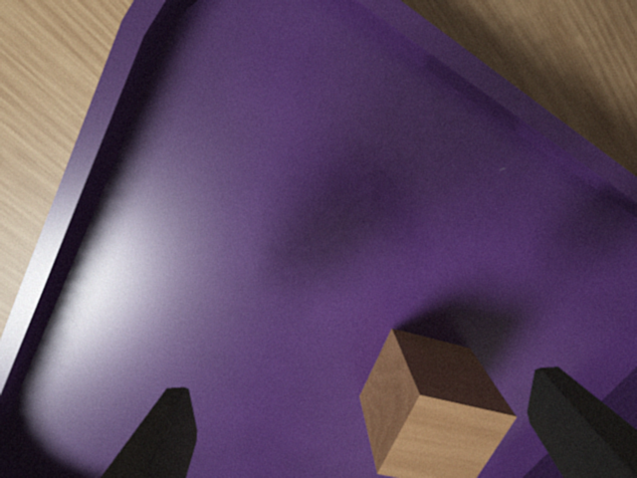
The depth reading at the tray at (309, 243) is 0.132 meters.
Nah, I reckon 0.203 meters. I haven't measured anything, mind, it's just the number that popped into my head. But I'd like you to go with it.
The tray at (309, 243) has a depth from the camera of 0.132 meters.
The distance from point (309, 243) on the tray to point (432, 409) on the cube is 0.063 meters.
